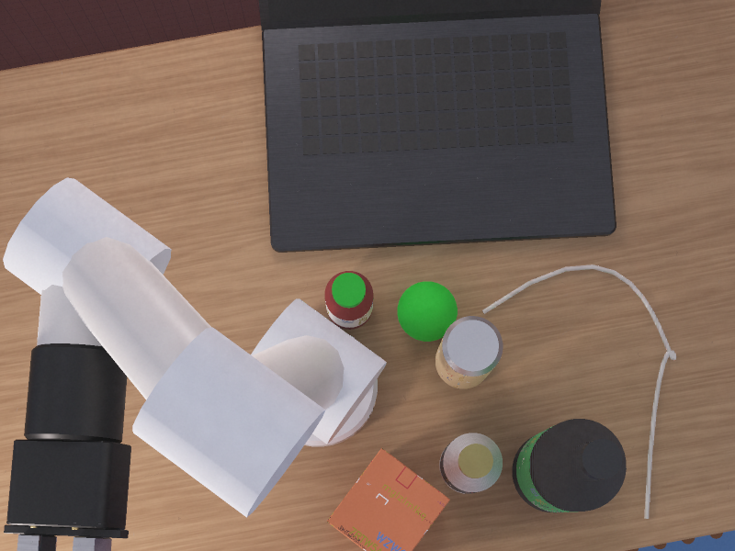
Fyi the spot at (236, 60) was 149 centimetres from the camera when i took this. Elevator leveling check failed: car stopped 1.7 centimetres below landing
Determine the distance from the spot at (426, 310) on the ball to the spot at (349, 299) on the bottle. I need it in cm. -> 9
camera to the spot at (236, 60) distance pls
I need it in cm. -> 149
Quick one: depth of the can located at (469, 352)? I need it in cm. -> 131
